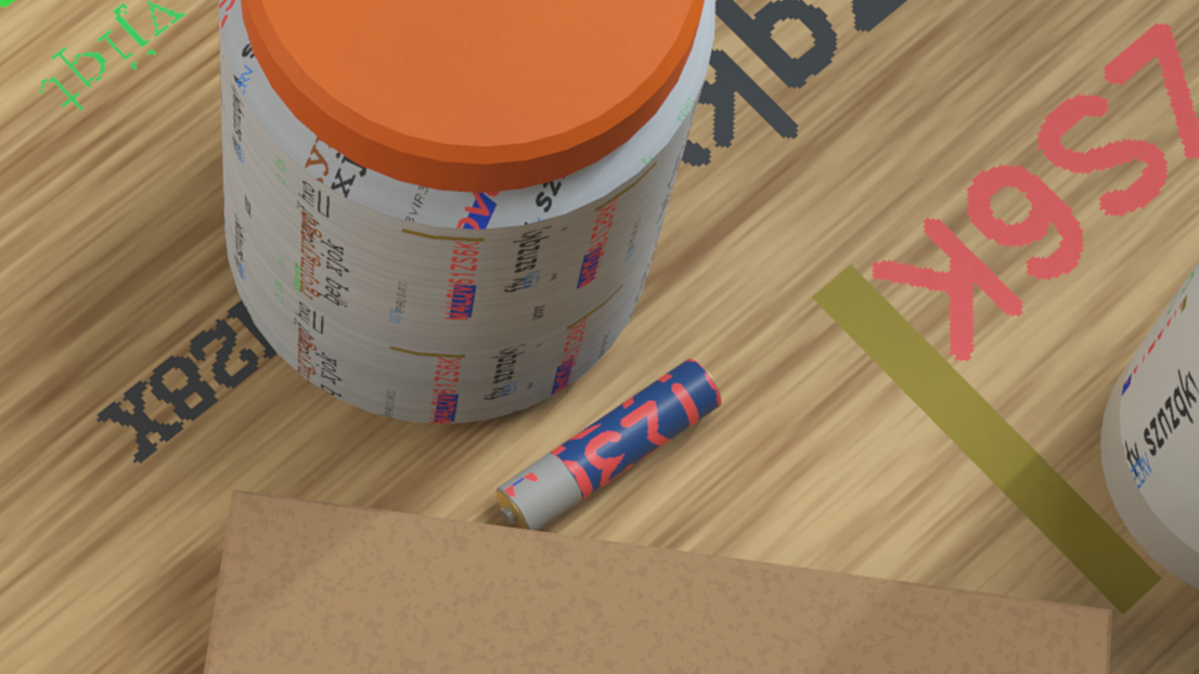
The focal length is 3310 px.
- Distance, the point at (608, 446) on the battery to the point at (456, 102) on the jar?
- 11.3 cm.
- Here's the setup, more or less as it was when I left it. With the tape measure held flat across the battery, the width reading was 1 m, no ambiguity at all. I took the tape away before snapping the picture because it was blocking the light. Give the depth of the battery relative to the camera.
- 59.3 cm.
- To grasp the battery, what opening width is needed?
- About 1 cm, going by the photo. Is 1 m a typo?
